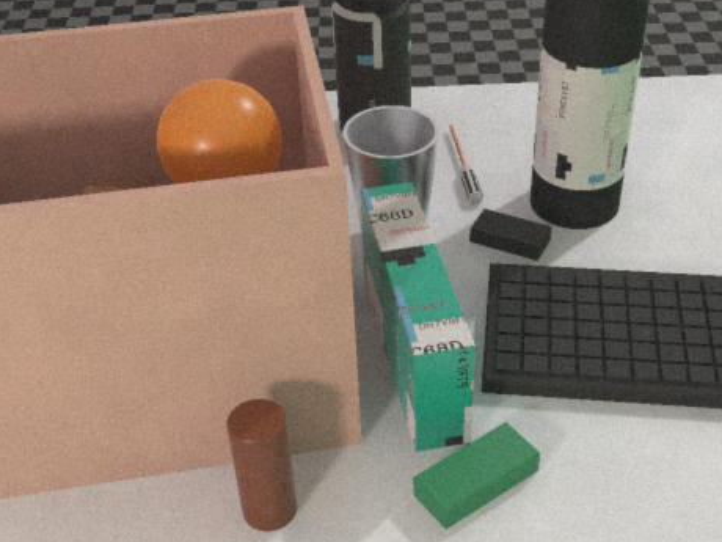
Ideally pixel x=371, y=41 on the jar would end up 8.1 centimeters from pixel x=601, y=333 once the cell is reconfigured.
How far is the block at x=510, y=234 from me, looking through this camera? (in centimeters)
86
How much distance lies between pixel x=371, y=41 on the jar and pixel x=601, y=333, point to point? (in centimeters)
32.7
